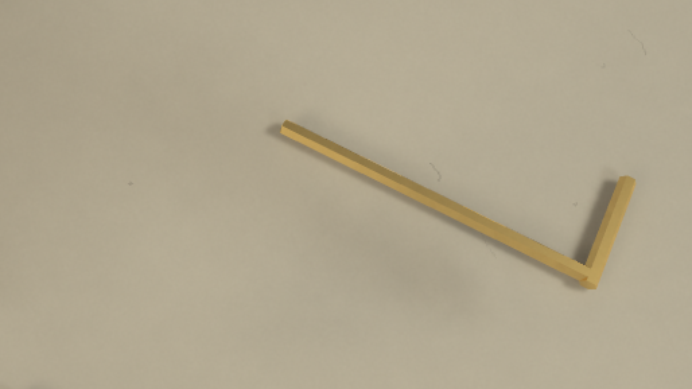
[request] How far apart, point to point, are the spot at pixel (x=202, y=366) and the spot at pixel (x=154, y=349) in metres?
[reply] That's roughly 0.011 metres.
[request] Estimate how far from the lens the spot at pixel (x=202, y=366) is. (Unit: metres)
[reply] Close to 0.129 metres.
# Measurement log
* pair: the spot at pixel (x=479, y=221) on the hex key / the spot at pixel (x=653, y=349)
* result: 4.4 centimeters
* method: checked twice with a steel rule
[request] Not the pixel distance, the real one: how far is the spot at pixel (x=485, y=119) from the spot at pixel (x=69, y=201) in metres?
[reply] 0.098 metres
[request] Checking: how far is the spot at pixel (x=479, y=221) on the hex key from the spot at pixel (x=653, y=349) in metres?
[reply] I get 0.044 metres.
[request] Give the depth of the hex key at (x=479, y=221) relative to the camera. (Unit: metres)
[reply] That's 0.144 metres.
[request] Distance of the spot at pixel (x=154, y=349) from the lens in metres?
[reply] Depth: 0.13 metres.
